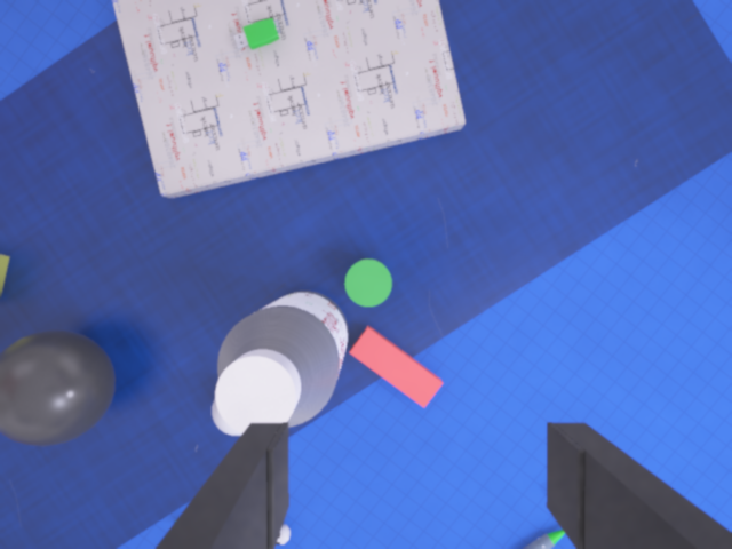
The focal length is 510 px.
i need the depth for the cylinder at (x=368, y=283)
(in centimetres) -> 30.4 cm
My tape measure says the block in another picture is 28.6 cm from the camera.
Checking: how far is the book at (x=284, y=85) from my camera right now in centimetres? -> 30.9 cm
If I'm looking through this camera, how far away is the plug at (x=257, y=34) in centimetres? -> 30.2 cm
